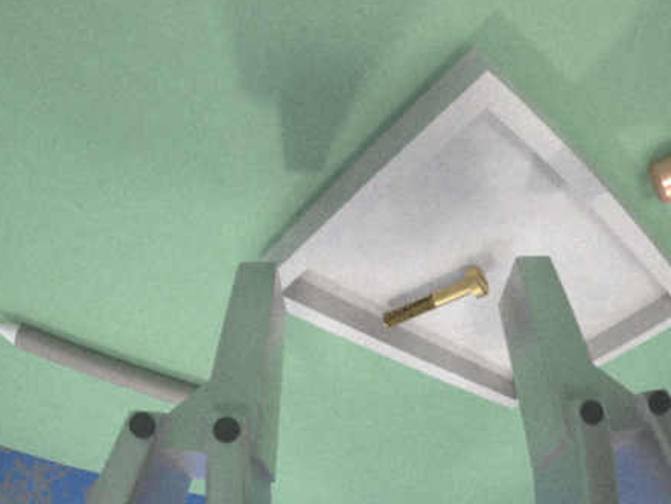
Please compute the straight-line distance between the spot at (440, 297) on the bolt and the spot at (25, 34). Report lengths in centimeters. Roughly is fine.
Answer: Approx. 13 cm
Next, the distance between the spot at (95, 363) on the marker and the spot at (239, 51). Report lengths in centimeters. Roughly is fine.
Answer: Approx. 15 cm
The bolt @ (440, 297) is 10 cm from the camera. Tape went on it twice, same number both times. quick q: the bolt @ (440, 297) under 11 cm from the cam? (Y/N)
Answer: Y
